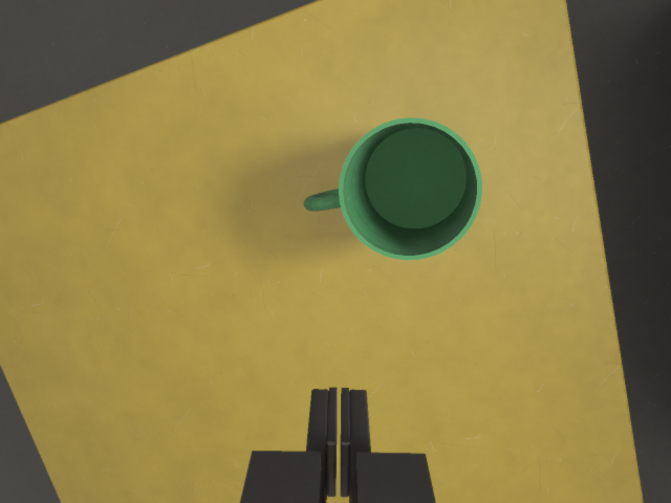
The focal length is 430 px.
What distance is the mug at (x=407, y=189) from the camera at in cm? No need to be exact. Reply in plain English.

The mug at (x=407, y=189) has a depth from the camera of 36 cm.

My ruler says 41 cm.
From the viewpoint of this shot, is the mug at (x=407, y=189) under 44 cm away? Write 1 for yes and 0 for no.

1

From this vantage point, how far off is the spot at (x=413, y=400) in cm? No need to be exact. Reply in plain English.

The spot at (x=413, y=400) sits 47 cm from the camera.

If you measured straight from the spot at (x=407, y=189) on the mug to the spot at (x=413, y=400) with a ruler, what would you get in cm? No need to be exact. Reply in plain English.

Measured in 3D, the distance from the spot at (x=407, y=189) on the mug to the spot at (x=413, y=400) is 23 cm.

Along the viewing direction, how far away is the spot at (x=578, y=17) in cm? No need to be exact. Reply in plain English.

Measured from the camera, the spot at (x=578, y=17) is 92 cm away.

